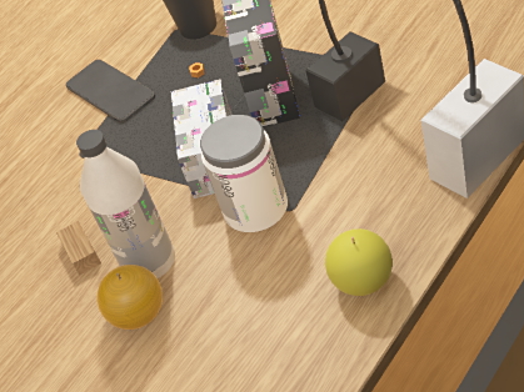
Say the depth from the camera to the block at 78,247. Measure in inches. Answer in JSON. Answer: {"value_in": 50.3}
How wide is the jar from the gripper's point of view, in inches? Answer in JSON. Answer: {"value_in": 3.1}
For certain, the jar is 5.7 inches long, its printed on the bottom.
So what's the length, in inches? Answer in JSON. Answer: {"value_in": 5.7}
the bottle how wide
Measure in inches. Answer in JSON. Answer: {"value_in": 2.6}
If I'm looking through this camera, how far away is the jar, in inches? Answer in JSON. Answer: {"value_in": 46.6}
